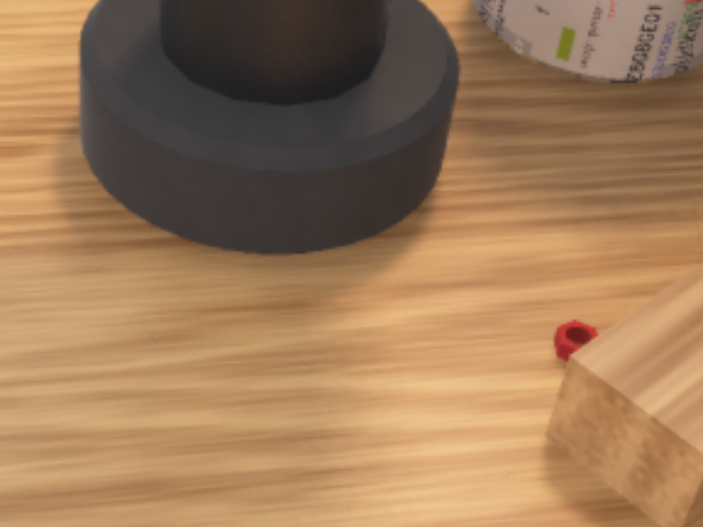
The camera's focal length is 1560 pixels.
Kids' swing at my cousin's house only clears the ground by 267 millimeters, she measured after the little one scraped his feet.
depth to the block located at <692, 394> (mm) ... 344
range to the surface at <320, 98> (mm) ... 393
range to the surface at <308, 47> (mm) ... 381
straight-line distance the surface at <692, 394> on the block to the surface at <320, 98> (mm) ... 118
